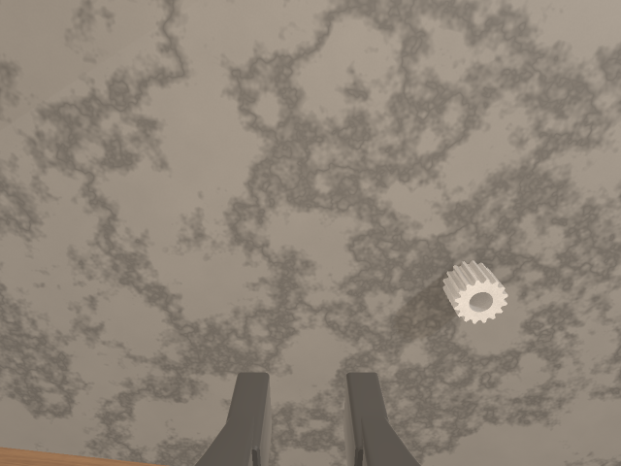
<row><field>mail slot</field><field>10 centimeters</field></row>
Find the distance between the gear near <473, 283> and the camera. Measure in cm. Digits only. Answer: 21.2
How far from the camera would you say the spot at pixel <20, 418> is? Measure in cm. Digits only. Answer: 28.9
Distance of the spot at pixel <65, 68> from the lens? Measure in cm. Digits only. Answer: 18.9
